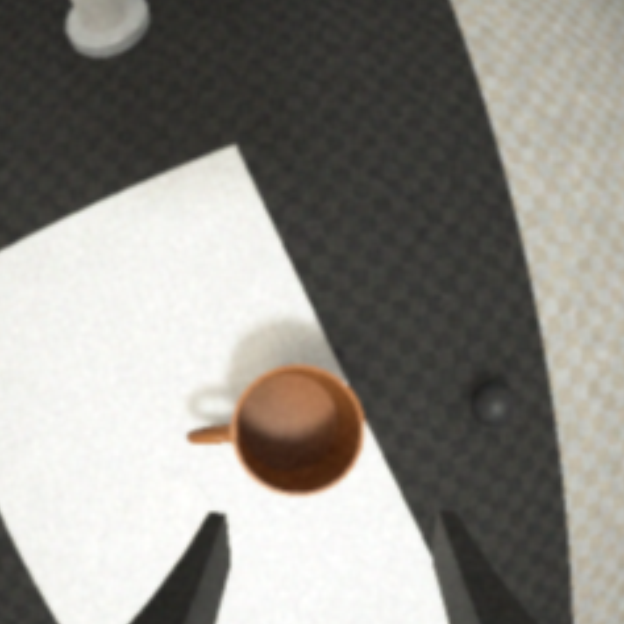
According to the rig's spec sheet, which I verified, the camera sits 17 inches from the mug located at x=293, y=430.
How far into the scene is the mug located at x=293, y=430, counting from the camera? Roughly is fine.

17 inches.

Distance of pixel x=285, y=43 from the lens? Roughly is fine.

The depth is 19 inches.

